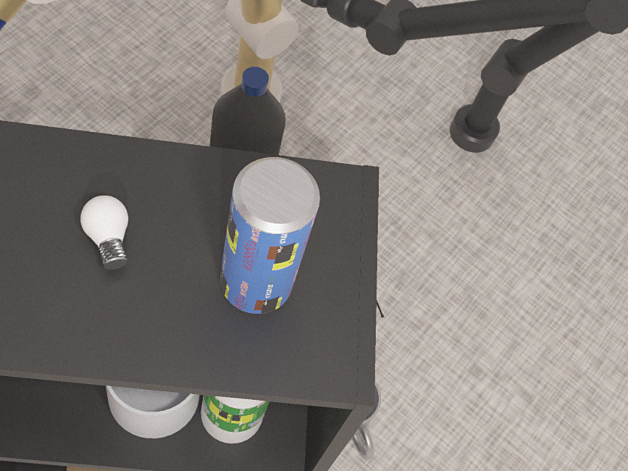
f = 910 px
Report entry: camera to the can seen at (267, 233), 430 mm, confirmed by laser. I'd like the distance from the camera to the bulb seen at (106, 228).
506 mm.
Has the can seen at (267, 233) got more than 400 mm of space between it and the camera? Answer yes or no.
Yes.
